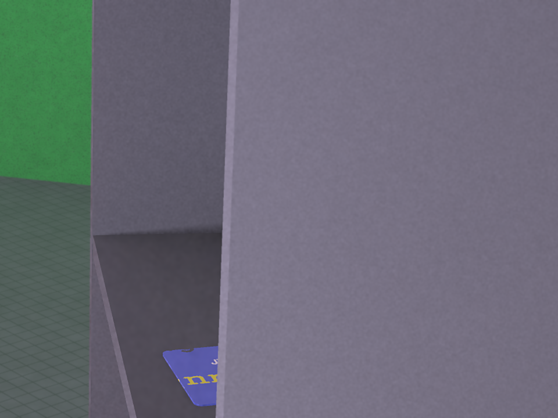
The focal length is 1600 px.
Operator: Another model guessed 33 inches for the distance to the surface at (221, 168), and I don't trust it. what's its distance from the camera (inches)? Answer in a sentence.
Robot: In camera coordinates, the surface at (221, 168) has a depth of 31.8 inches.
